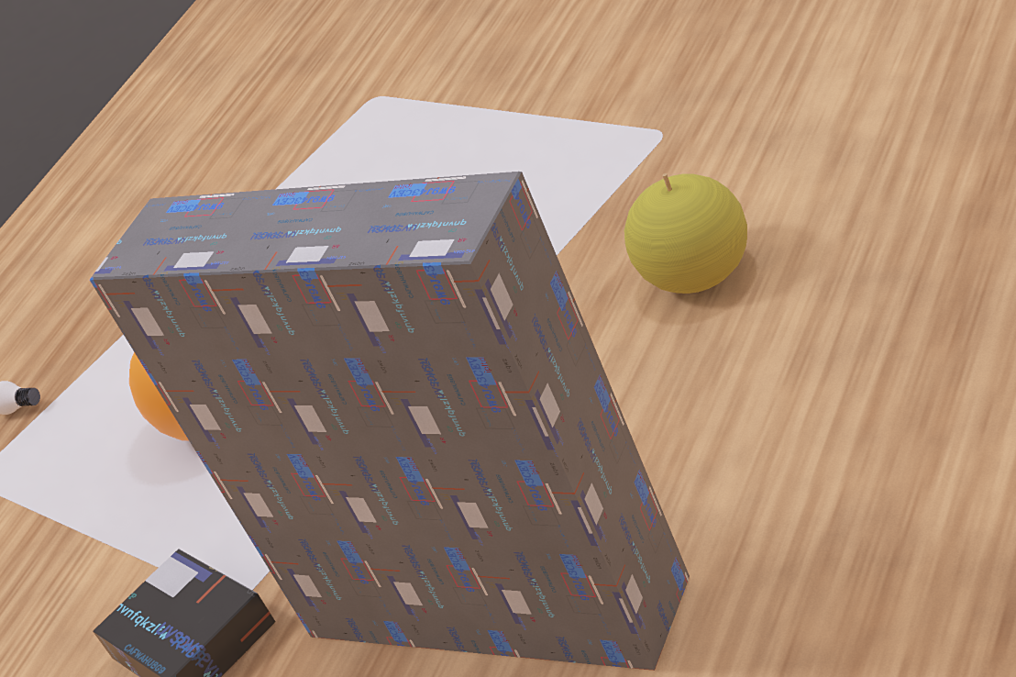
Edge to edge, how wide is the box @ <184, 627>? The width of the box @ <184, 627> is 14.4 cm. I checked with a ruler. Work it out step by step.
True size = 14.4 cm (as stated)
Answer: 14.4 cm
